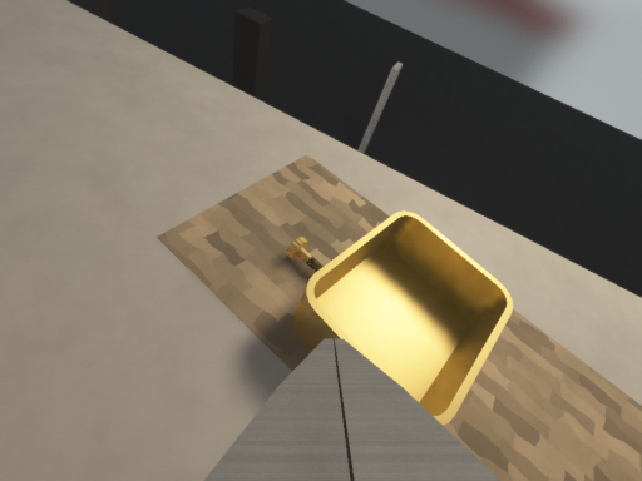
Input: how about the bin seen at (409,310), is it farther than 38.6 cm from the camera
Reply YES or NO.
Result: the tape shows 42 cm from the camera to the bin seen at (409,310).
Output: YES
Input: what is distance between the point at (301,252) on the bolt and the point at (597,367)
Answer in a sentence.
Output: The 3D distance between the point at (301,252) on the bolt and the point at (597,367) comes to 46.6 cm.
